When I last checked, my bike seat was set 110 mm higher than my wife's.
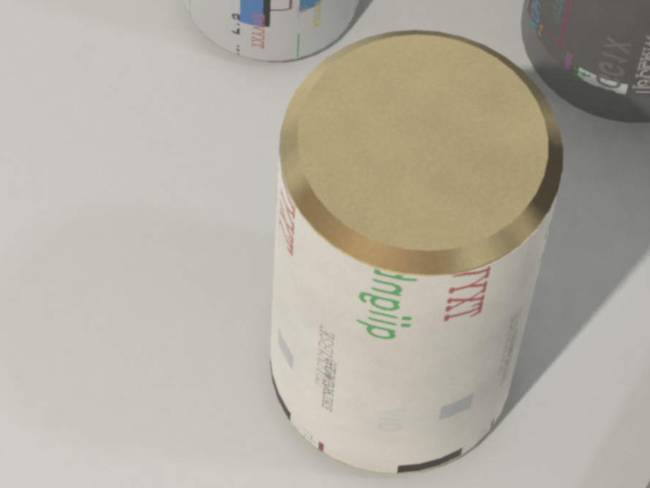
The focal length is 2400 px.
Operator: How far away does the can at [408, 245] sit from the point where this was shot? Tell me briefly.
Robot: Roughly 539 mm.
